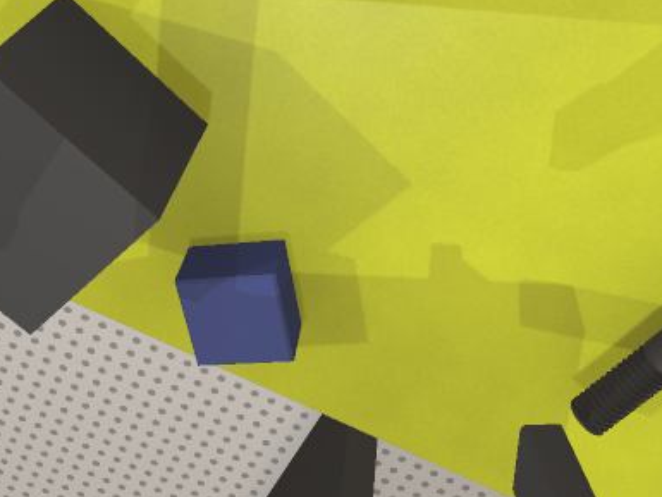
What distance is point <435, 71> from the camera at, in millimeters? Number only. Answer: 181
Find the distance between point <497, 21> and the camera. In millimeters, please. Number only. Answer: 174
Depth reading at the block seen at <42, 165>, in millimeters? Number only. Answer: 156
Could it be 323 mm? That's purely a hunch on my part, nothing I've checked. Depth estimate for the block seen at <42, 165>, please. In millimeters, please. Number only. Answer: 156
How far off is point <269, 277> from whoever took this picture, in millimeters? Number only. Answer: 194
